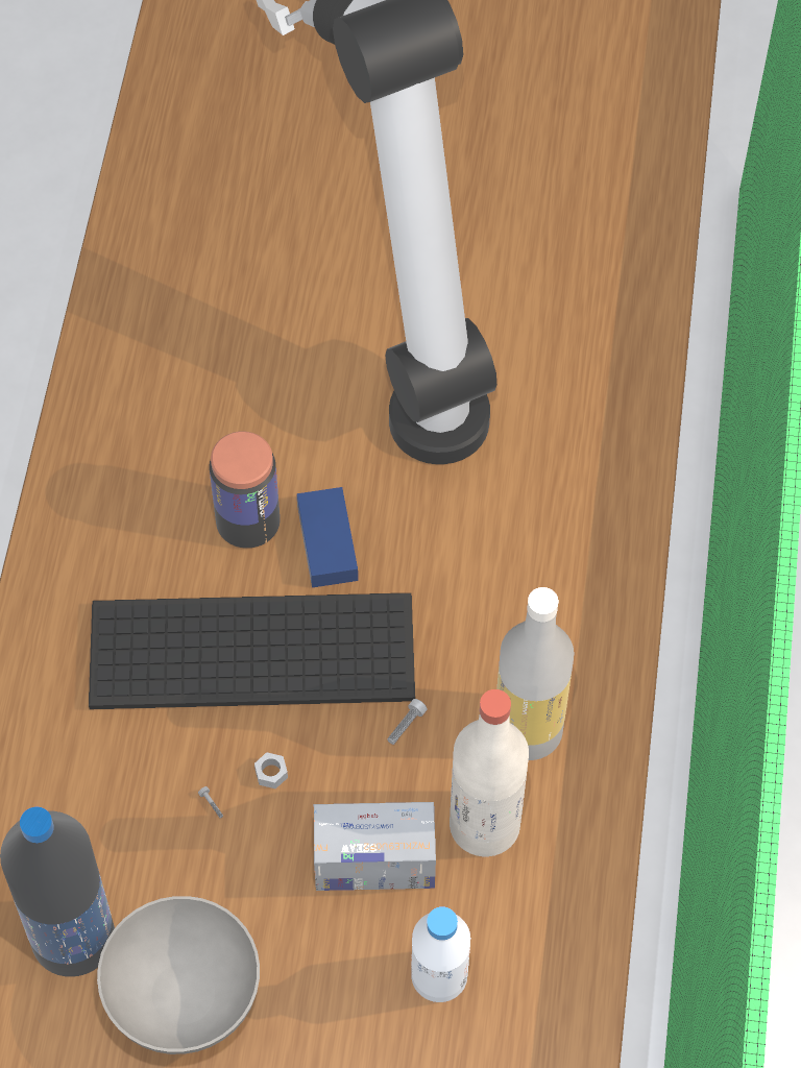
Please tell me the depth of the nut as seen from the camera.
2.65 m
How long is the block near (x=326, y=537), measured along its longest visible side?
0.11 m
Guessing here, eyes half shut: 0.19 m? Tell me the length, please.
0.11 m
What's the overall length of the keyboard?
0.36 m
